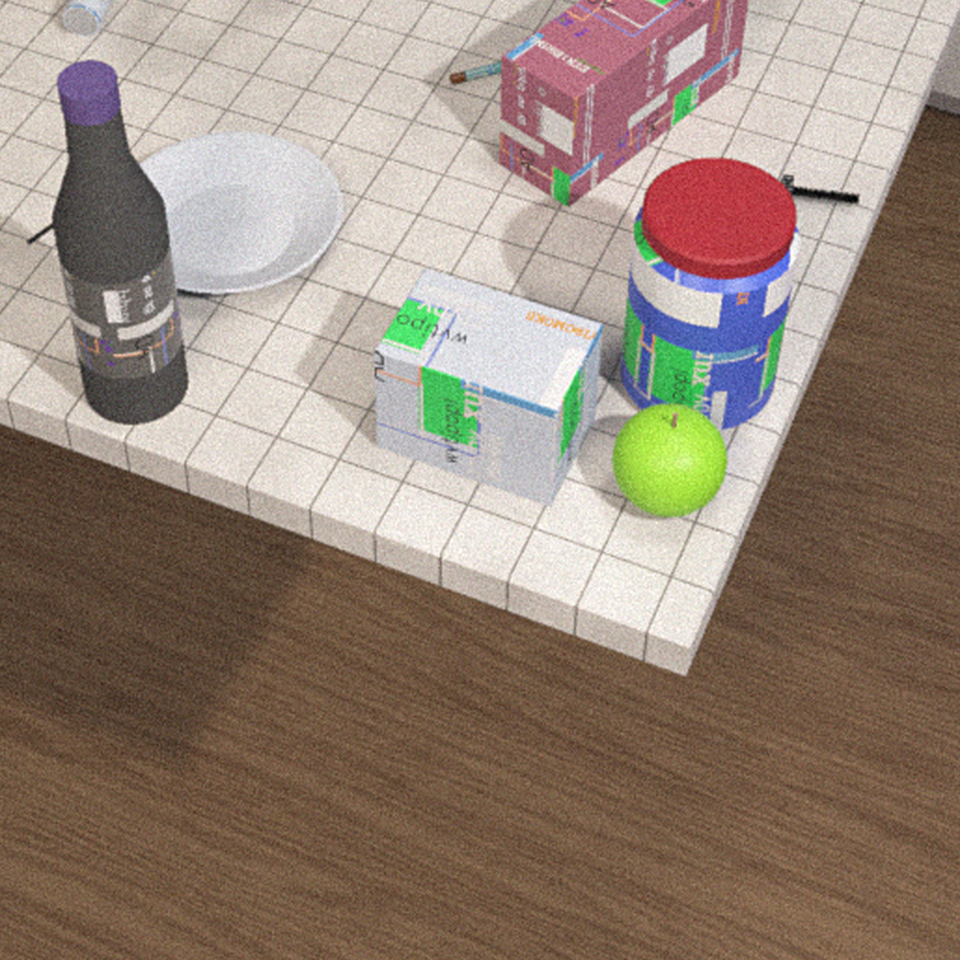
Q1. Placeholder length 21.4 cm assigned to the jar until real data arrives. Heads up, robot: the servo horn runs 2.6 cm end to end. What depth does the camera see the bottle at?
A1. 106.3 cm.

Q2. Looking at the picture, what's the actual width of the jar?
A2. 8.4 cm.

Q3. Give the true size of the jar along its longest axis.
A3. 13.6 cm.

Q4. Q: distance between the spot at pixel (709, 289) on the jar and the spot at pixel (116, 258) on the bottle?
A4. 30.7 cm.

